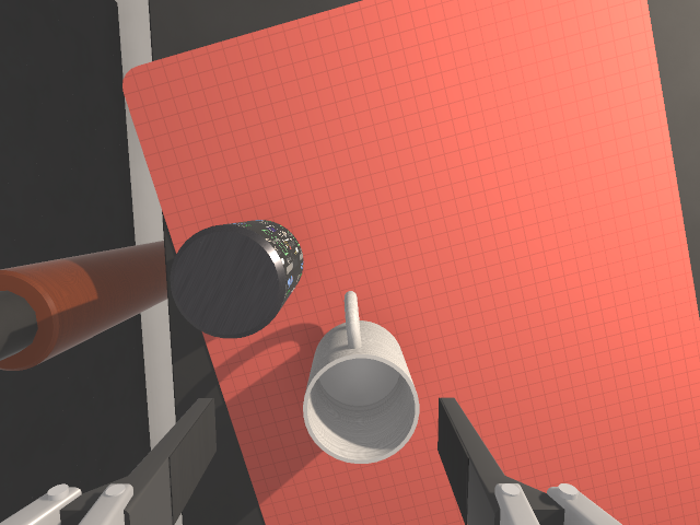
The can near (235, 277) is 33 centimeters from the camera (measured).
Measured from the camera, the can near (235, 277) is 33 centimeters away.
